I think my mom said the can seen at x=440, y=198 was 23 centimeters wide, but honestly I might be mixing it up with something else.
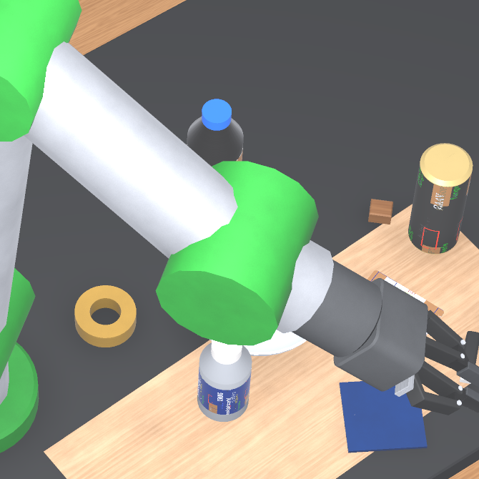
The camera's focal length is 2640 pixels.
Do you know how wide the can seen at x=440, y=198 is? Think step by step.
Depth ≈ 267.3 cm
Endpoints: (414, 193), (464, 203)
Apparent span = √((464 - 414)² + (203 - 193)²) = 51 px
True span = depth · apparent span / focal length = 267.3 · 51 / 2640 = 5.2 cm
